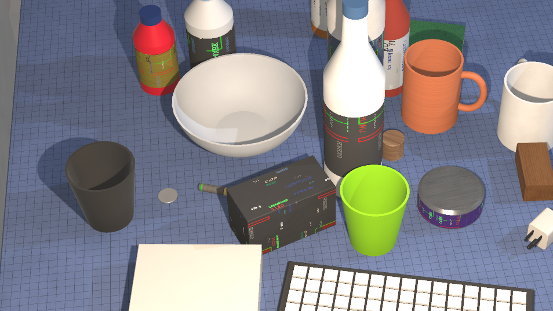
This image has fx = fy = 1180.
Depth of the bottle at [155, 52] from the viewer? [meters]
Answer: 1.6
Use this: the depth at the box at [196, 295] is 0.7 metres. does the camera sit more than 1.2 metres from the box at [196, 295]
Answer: no
